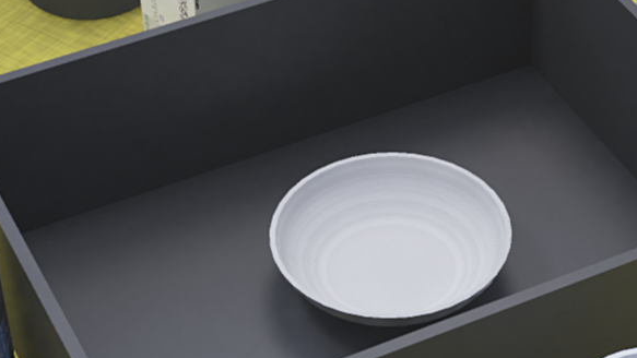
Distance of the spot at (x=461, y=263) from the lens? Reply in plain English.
Its depth is about 47in.

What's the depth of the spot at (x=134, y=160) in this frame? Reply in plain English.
Close to 49in.

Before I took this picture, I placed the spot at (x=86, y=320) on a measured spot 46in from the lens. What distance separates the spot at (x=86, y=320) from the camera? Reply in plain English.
It's 46in.

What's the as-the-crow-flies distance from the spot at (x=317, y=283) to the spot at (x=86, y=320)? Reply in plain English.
I get 5in.

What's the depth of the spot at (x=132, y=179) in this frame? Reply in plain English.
49in.

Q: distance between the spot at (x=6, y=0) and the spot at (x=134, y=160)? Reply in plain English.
Straight line: 9in.

